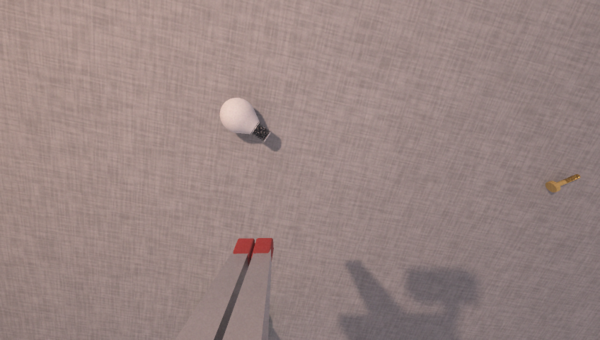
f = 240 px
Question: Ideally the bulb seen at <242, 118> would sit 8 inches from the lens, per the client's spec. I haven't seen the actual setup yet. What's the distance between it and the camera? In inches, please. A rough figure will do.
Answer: 10 inches

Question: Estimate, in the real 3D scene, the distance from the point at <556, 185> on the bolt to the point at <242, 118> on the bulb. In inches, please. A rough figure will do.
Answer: 15 inches

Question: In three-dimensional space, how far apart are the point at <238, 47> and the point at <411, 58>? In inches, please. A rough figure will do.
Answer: 7 inches

